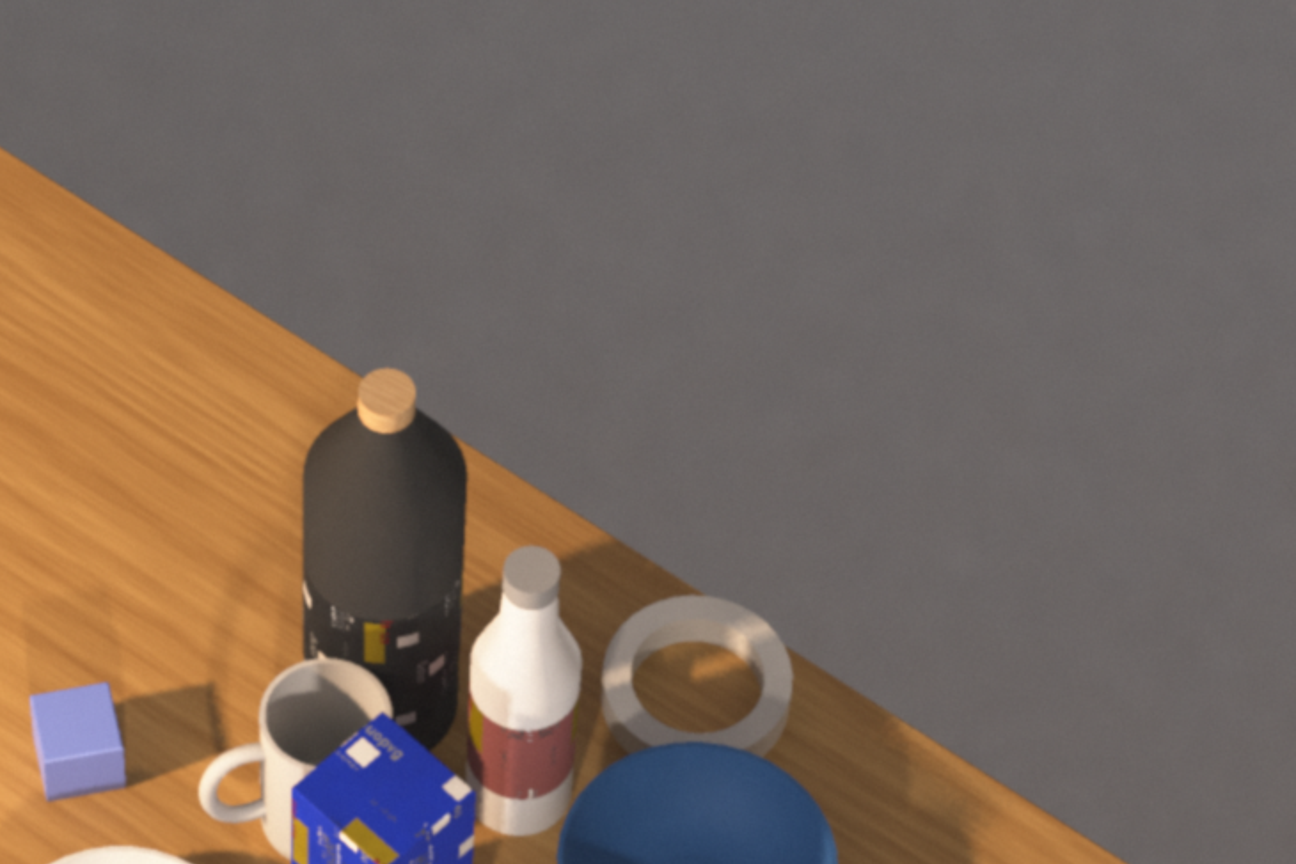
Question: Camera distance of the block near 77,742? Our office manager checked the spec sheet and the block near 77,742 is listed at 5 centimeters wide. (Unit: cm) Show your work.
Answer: Real size ~ 5.0 cm (from the question)
Edge pixels: (35, 749), (119, 734)
Size in the image = sqrt((119 - 35)**2 + (749 - 734)**2) = 85 px
Focal length ~ 5640 px
Depth = focal length * real size / size in the image = 5640 * 5.0 / 85 = 331.8 cm
